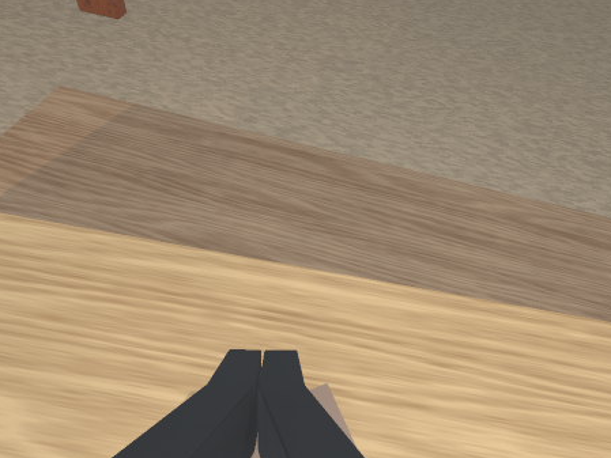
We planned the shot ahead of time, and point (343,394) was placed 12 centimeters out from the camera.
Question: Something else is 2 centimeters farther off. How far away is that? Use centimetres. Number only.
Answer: 14

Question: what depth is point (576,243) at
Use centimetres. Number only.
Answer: 17

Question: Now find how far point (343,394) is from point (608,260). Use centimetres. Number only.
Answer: 13

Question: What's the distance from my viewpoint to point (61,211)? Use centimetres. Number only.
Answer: 15

